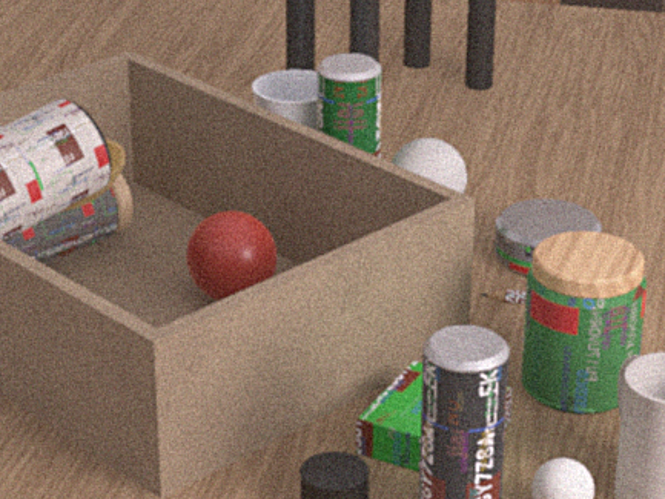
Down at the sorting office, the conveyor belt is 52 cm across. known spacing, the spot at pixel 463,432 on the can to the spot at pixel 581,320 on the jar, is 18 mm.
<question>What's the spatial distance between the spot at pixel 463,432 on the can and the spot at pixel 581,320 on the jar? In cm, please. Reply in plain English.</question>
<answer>That 18 mm doesn't fit this picture. I'd estimate 17.6 cm.</answer>
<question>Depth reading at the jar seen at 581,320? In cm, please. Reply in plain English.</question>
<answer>Somewhere near 131.7 cm.</answer>
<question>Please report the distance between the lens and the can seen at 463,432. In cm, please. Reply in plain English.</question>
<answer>Roughly 118 cm.</answer>
